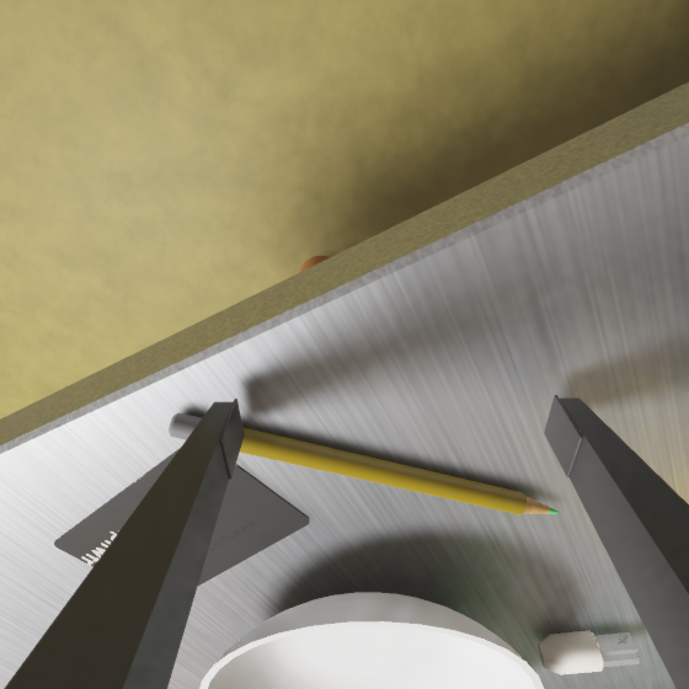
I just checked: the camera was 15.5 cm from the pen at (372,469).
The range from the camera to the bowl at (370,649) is 22.6 cm.
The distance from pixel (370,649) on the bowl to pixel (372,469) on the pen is 13.3 cm.
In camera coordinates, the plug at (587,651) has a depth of 21.3 cm.
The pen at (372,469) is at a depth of 15.5 cm.
